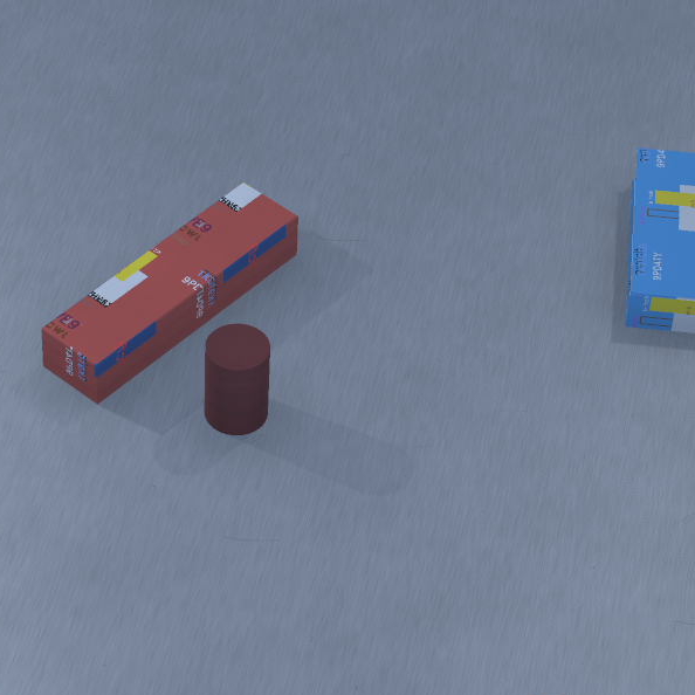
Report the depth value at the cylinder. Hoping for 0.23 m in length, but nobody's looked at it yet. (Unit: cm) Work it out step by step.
Physical span ≈ 6.8 cm
Edge pixels: (237, 324), (237, 434)
Apparent span = 434 - 324 = 110 px
Focal length ≈ 2830 px
Distance = focal length * physical span / apparent span = 2830 * 6.8 / 110 = 174.9 cm
